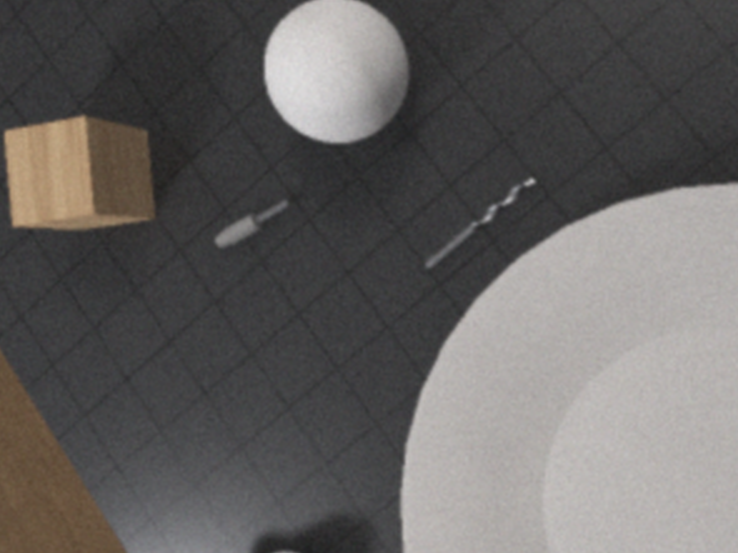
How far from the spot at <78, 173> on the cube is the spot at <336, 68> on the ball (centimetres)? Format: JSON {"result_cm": 12.8}
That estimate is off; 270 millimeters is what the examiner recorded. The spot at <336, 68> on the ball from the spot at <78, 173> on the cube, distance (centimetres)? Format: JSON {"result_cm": 27}
